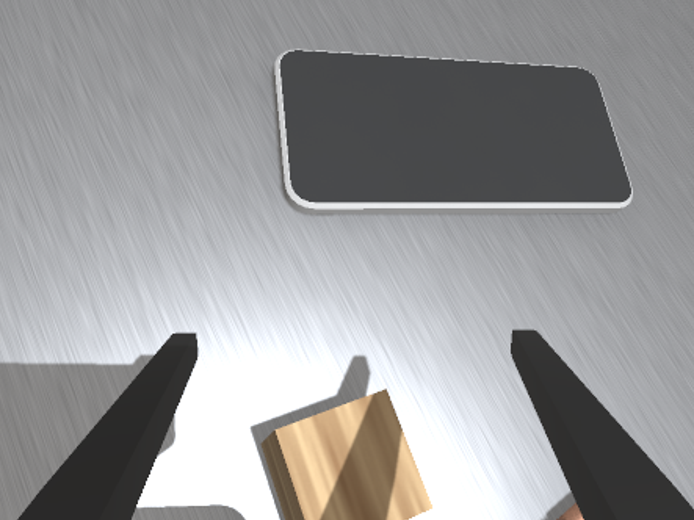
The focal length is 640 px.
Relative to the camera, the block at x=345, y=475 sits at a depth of 19 centimeters.
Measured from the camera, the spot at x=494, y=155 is 28 centimeters away.
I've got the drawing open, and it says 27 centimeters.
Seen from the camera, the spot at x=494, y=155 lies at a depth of 27 centimeters.
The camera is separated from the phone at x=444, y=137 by 27 centimeters.
